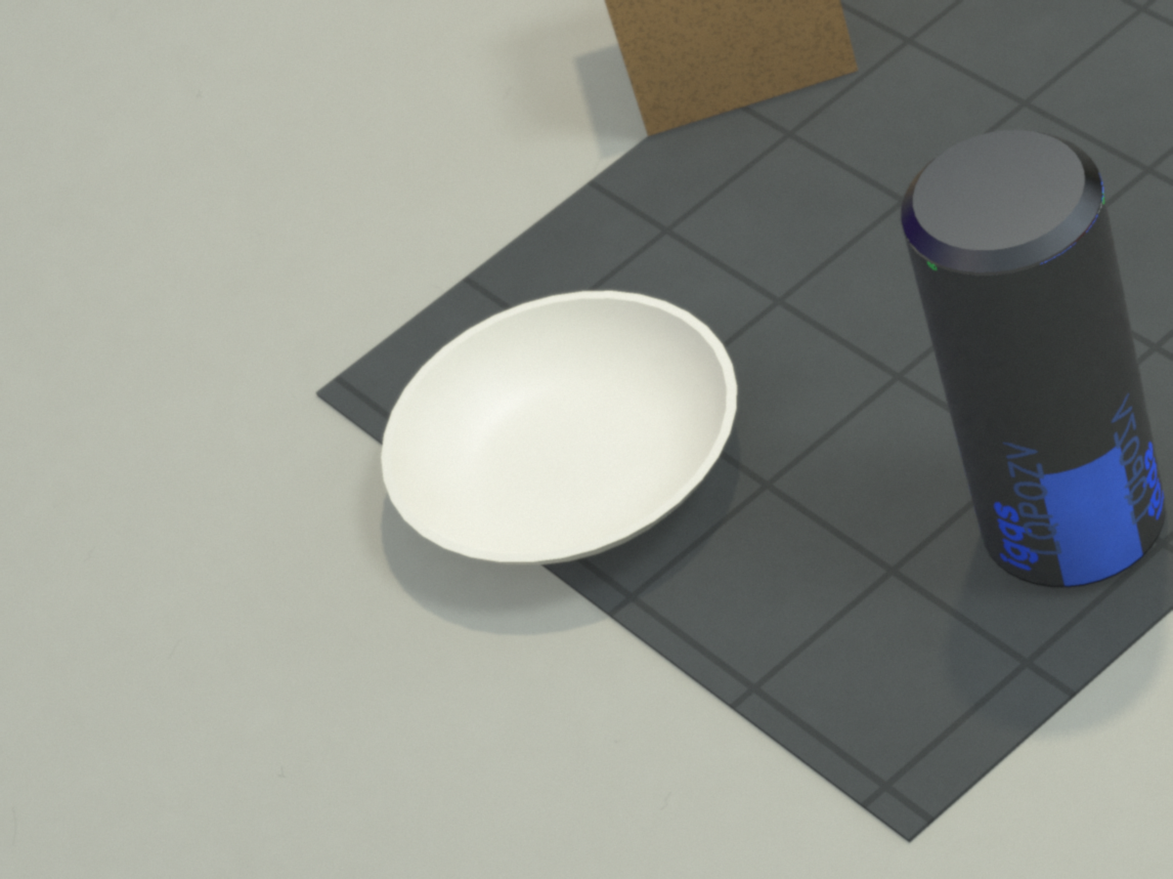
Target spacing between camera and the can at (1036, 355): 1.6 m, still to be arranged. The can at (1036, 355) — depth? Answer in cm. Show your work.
True size ≈ 5.2 cm
Edge pixels: (943, 382), (1132, 335)
Apparent size = sqrt((1132 - 943)^2 + (382 - 335)^2) = 195 px
Focal length ≈ 3490 px
Distance from the camera = focal length * true size / apparent size = 3490 * 5.2 / 195 = 93.1 cm
